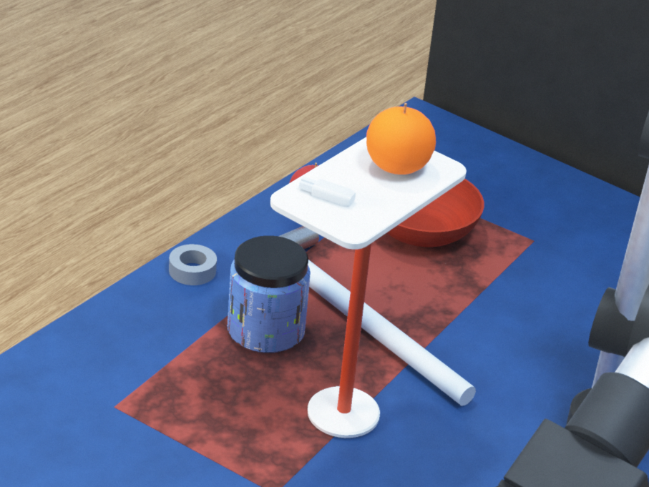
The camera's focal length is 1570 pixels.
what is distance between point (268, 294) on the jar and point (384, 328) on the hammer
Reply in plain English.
My estimate is 0.15 m.
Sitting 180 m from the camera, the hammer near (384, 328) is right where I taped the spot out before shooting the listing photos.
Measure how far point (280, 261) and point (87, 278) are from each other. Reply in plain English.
I get 1.6 m.
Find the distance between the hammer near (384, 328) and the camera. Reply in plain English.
I think there's been a mix-up: it looks like 1.76 m, not 180 m.
